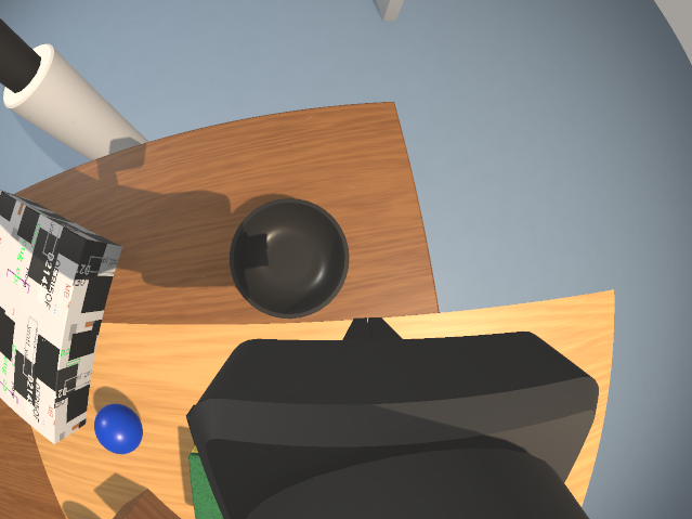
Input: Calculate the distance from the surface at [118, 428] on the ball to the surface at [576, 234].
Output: Around 141.7 cm.
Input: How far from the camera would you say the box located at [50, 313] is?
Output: About 16 cm.
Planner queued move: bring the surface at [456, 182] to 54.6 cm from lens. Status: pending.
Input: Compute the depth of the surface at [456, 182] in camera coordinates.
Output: Maybe 99.1 cm.
